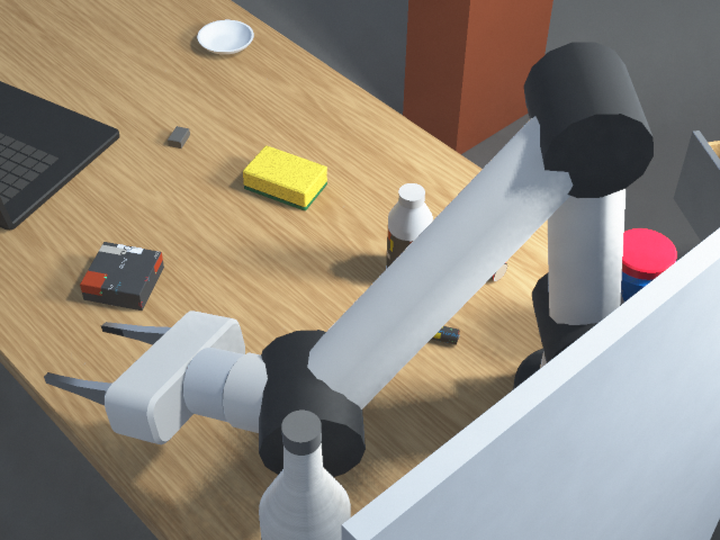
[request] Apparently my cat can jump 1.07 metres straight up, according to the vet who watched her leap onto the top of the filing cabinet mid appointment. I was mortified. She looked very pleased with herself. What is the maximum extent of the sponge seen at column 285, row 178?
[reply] 0.1 metres
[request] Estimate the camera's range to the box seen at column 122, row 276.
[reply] 1.34 metres
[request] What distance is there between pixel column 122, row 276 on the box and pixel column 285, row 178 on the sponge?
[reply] 0.25 metres
